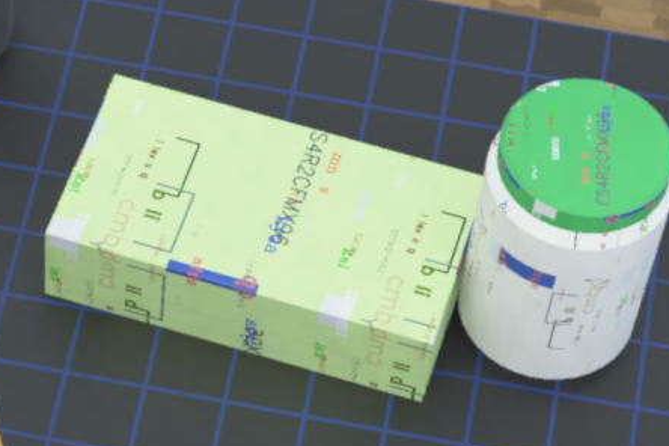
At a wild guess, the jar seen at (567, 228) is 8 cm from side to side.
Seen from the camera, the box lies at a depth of 121.1 cm.
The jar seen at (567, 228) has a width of 7.5 cm.
